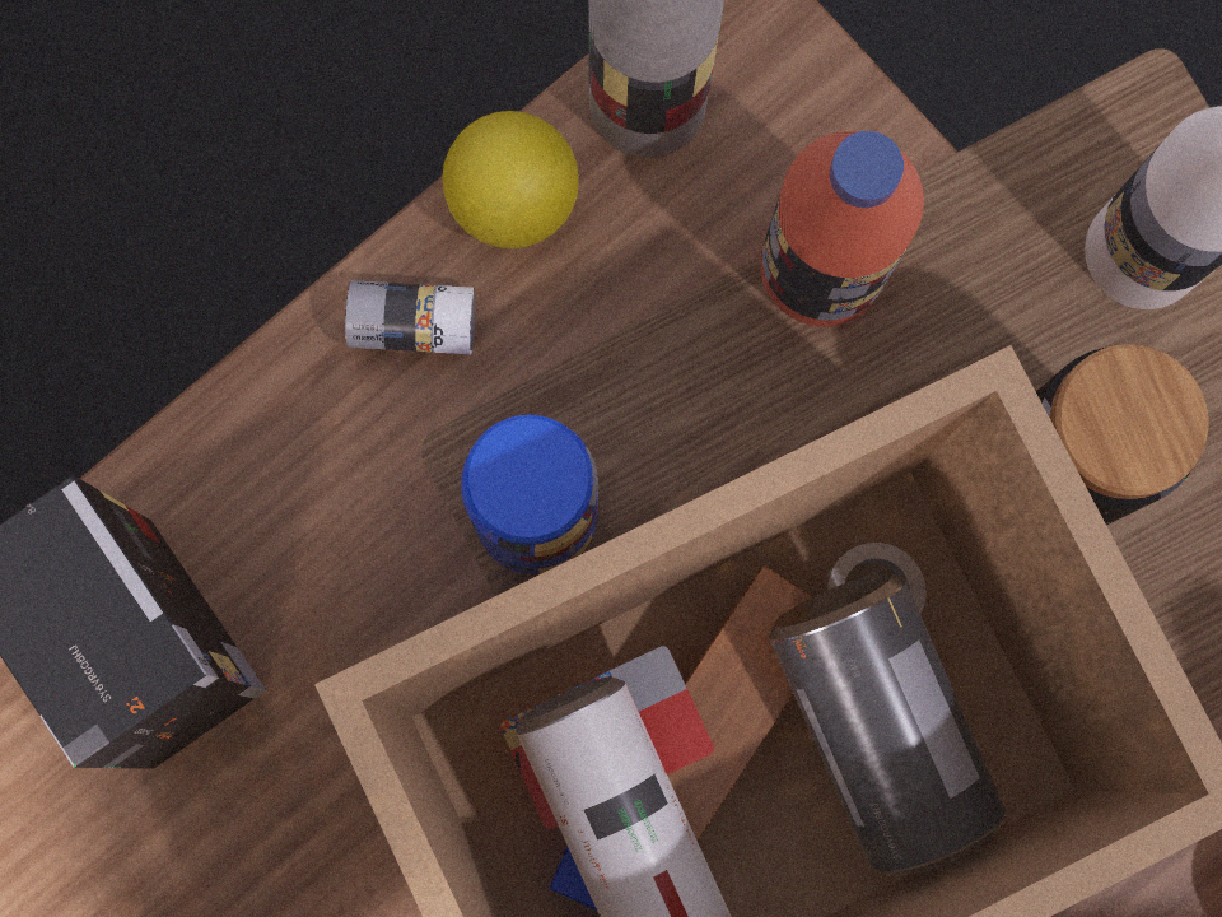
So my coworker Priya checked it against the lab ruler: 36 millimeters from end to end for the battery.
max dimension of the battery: 36 millimeters
